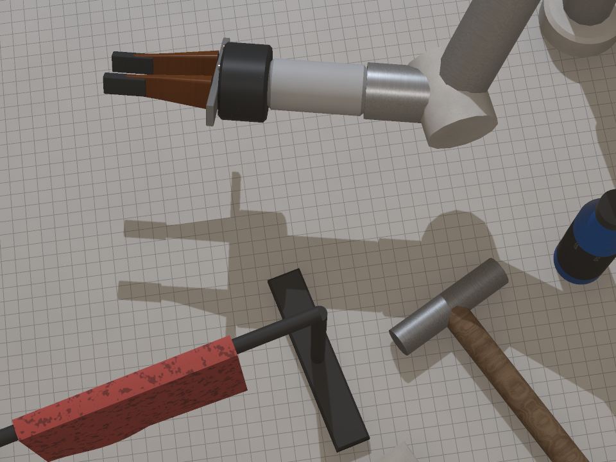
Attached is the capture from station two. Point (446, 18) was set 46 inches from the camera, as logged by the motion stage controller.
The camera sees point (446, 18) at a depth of 46 inches.
